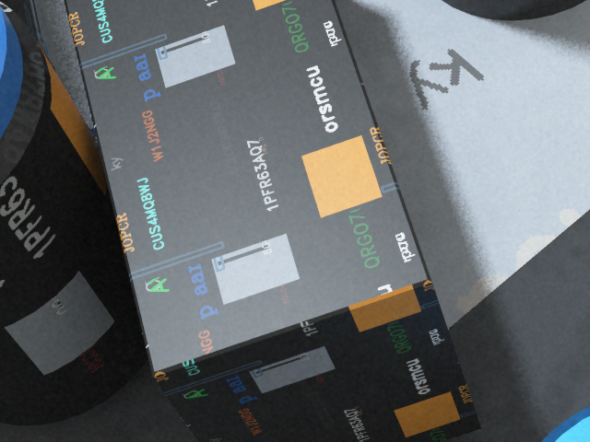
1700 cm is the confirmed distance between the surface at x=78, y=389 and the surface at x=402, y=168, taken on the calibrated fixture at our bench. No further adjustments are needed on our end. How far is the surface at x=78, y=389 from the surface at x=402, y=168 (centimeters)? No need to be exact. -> About 12 cm, going by the photo. Is 1700 cm a typo?
